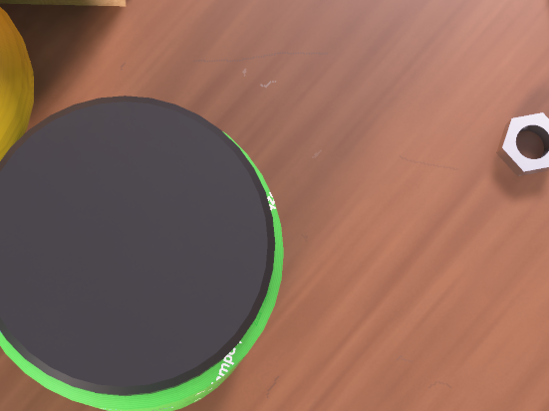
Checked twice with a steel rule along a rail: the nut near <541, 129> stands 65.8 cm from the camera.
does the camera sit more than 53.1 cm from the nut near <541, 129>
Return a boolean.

True

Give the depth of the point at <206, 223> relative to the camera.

Roughly 46.2 cm

